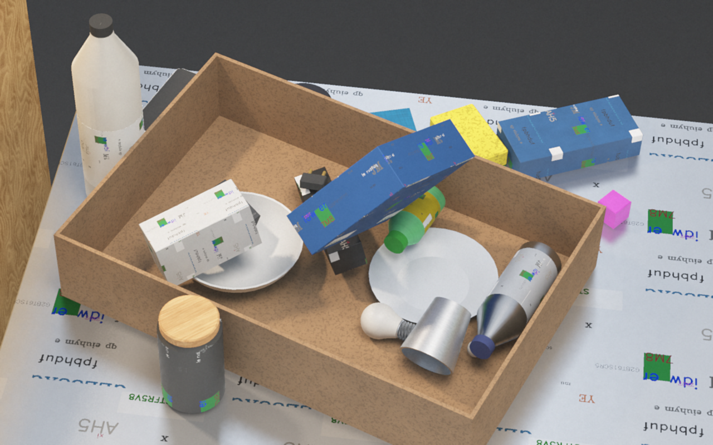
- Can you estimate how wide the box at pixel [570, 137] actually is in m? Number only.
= 0.1
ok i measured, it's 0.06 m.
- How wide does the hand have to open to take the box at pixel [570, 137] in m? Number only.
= 0.06
